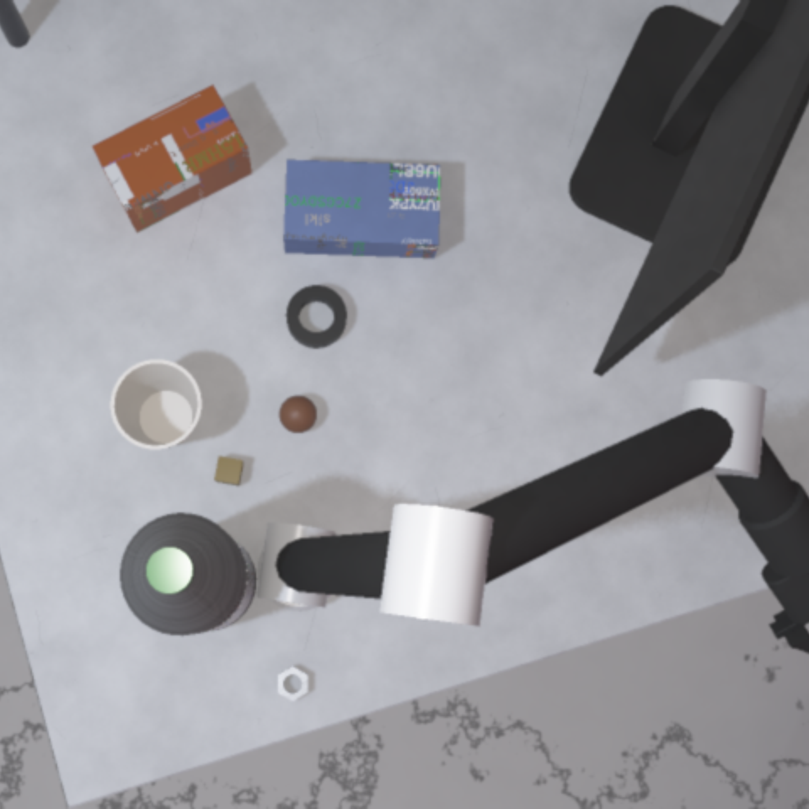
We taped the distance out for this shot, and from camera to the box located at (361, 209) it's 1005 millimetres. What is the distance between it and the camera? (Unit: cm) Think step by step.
Depth = 100.5 cm (from the question)
No estimate is needed, so the answer is 100.5 cm.
